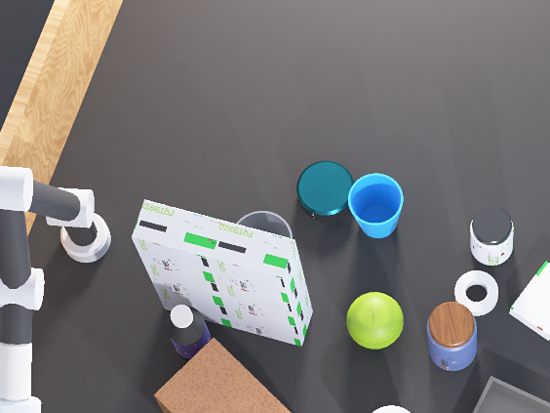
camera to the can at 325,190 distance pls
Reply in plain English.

It's roughly 321 cm from the lens.

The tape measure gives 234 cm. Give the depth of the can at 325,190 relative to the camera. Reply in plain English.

234 cm from the camera.

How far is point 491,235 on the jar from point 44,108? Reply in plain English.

48 cm

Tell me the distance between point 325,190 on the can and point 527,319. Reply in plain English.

Straight line: 25 cm.

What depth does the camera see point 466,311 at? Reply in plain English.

That's 221 cm.

